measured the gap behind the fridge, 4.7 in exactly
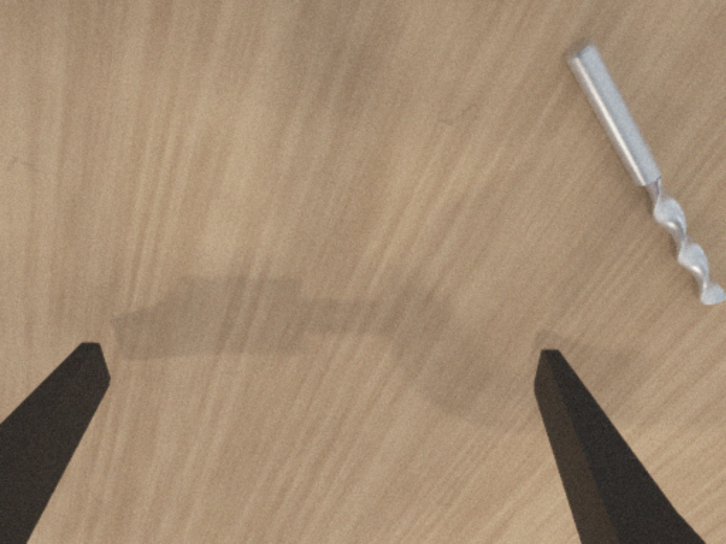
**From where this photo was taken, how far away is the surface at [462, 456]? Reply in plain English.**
Around 5.9 in.

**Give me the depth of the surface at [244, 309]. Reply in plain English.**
That's 4.8 in.

